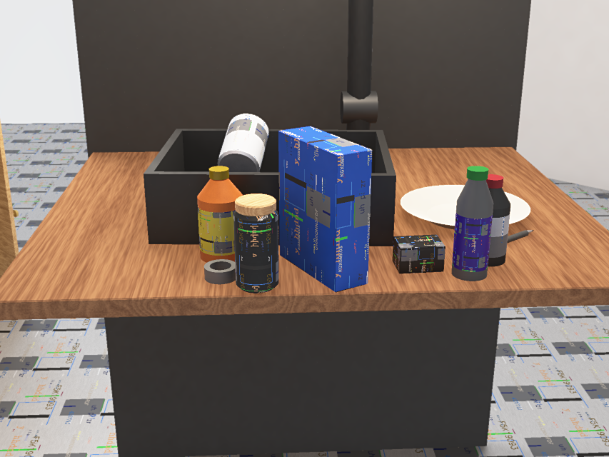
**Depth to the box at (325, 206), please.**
109.7 centimeters.

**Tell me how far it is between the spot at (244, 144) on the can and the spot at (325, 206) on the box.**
Roughly 30.5 centimeters in a straight line.

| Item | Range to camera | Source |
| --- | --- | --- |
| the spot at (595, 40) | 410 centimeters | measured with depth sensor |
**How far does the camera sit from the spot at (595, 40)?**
The depth is 410 centimeters.

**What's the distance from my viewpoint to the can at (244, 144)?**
The camera is 134.5 centimeters from the can at (244, 144).

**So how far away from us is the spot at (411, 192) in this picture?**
The depth is 146.3 centimeters.

